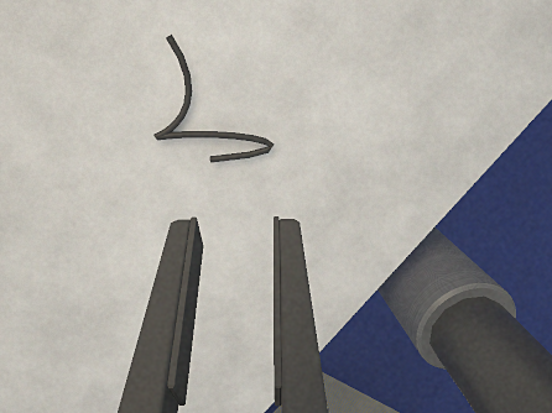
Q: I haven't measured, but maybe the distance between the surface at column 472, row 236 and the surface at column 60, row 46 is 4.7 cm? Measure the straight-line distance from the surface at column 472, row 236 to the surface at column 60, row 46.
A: ~132.6 cm
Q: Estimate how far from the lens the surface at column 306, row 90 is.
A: ~30.1 cm
